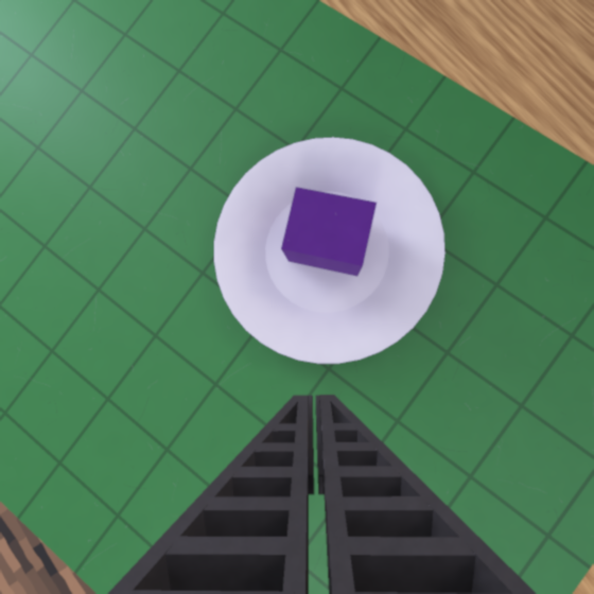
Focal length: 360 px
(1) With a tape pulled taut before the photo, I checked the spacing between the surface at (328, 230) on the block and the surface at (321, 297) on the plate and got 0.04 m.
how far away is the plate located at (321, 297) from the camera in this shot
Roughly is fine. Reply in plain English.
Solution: The plate located at (321, 297) sits 0.19 m from the camera.
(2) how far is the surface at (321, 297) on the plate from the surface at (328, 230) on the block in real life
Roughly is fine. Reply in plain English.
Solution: The 3D distance between the surface at (328, 230) on the block and the surface at (321, 297) on the plate comes to 0.04 m.
